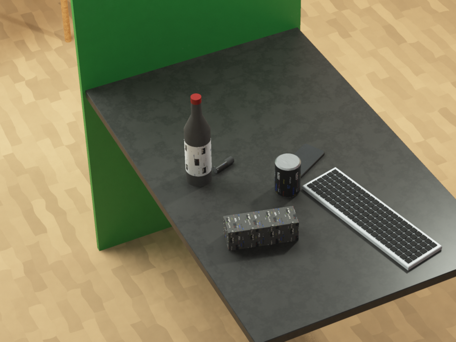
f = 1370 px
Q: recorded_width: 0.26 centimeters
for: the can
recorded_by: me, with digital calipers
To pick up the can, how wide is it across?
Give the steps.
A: 0.26 centimeters can't be right, so I'll go by the picture.
Distance from the camera ~ 388.9 cm
Opposite edges: (274, 175), (300, 175)
Size in the image = 300 - 274 = 26 px
True size = distance from the camera * size in the image / focal length = 388.9 * 26 / 1370 = 7.4 cm
